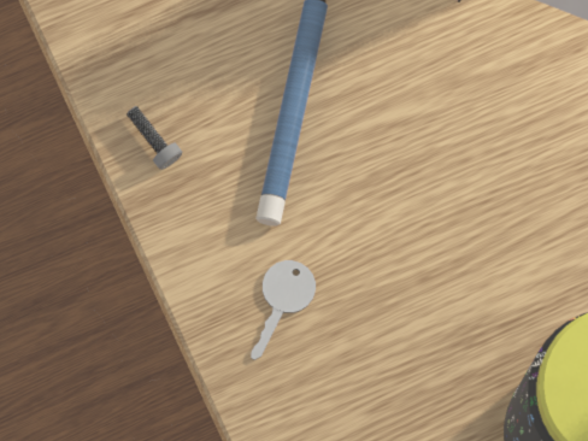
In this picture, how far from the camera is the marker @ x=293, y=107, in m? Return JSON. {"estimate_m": 1.57}
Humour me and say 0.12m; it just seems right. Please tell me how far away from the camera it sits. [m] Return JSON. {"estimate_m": 1.57}
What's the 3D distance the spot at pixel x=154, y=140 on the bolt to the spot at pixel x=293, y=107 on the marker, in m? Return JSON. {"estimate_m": 0.07}
